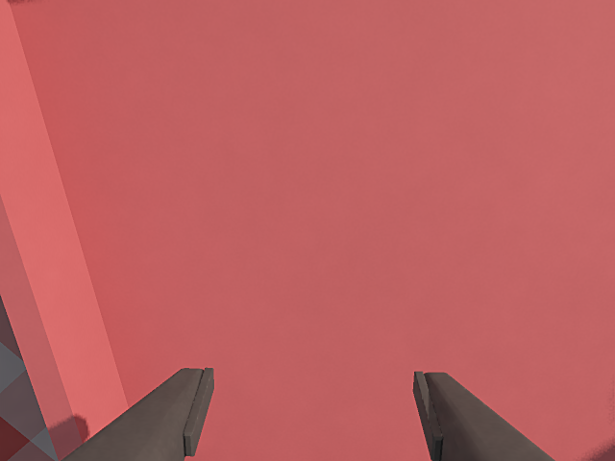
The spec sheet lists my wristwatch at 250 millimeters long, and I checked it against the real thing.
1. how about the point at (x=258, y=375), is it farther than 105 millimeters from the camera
yes
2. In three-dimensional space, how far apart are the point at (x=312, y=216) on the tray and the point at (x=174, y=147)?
37 millimeters
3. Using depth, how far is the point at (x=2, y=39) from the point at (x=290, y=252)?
80 millimeters
